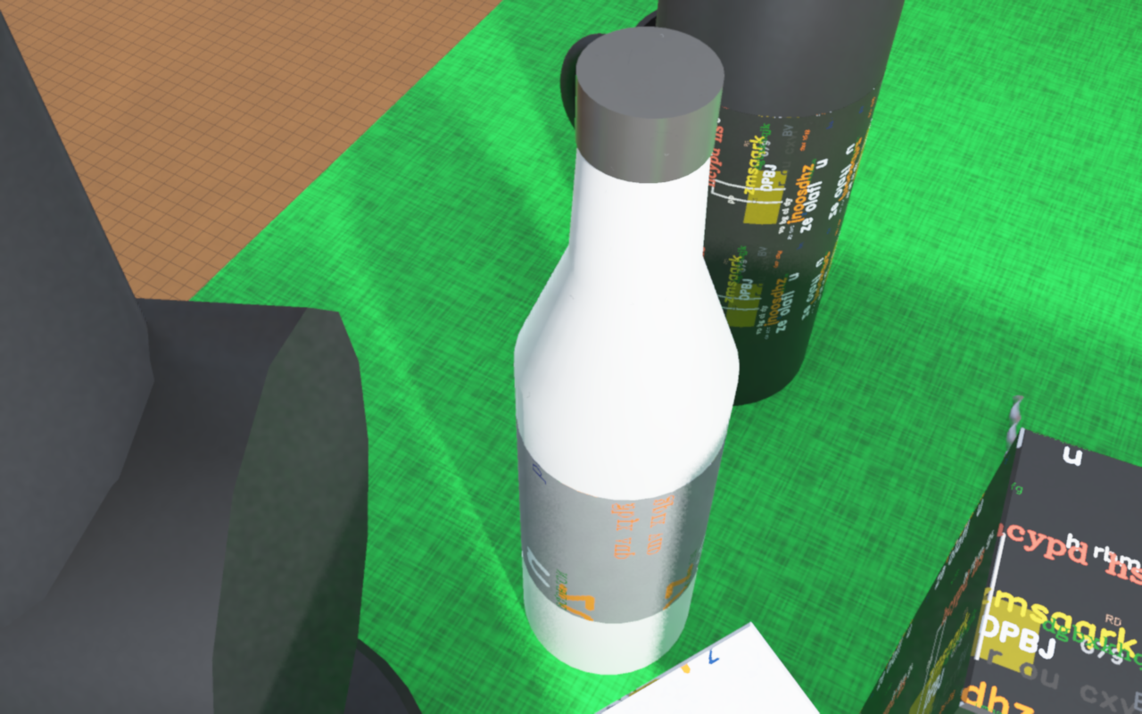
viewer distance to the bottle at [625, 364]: 26.7 cm
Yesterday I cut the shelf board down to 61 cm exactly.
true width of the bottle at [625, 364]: 5.7 cm
